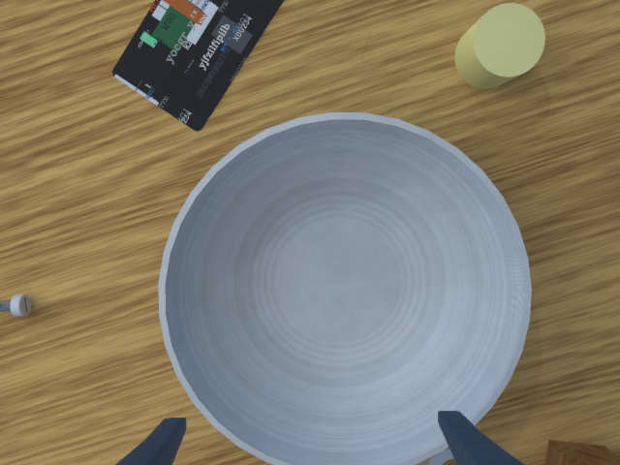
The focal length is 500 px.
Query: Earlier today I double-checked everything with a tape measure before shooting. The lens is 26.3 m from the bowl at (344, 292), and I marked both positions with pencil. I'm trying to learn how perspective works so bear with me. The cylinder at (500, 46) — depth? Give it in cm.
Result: I'd estimate 22.5 centimeters.
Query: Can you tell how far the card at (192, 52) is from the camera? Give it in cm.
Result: That's 25.4 centimeters.
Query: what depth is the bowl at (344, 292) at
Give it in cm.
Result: That 26.3 m doesn't fit this picture. I'd estimate 26.3 centimeters.
